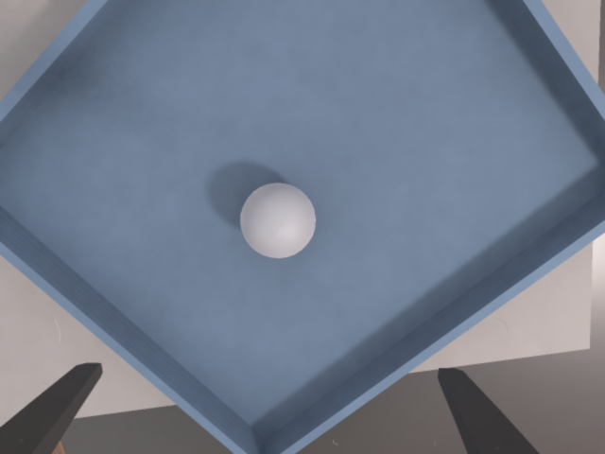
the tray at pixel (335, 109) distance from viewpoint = 260 mm
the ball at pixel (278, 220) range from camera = 237 mm
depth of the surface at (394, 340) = 307 mm
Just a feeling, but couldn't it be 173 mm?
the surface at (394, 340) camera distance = 307 mm
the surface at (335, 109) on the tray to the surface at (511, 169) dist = 112 mm
